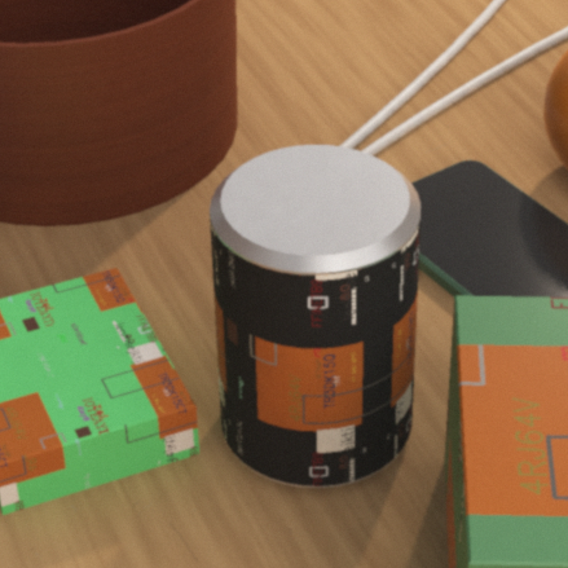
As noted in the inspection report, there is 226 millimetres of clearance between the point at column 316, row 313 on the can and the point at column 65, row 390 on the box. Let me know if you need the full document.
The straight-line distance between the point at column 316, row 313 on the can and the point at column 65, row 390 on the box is 226 millimetres.
